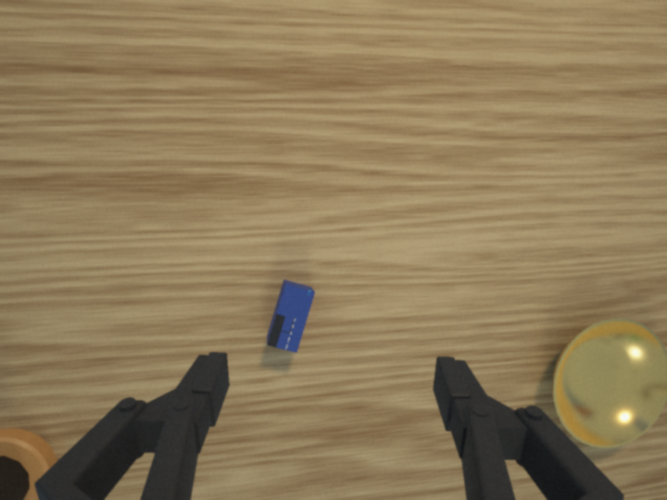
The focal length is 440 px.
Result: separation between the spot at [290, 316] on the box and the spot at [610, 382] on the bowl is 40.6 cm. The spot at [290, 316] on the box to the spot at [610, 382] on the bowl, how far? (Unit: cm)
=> 40.6
